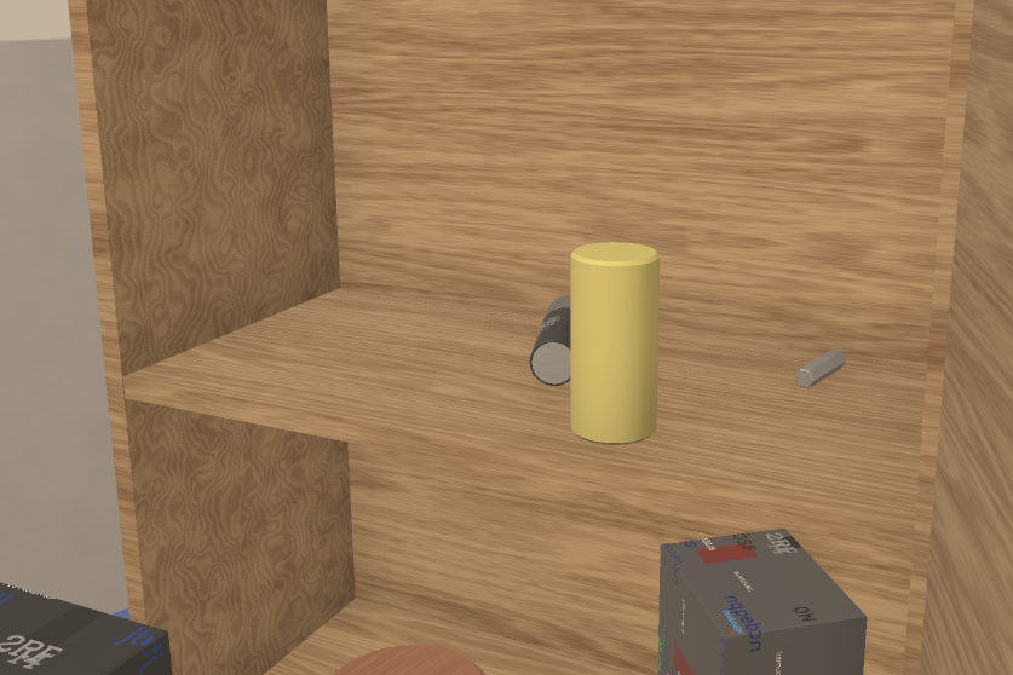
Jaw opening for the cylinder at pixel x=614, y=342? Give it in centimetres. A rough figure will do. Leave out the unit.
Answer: 3
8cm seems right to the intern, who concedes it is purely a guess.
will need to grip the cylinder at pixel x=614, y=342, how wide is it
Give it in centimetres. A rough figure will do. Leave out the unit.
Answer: 3
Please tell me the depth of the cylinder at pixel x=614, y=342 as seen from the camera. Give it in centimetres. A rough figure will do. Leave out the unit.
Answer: 43
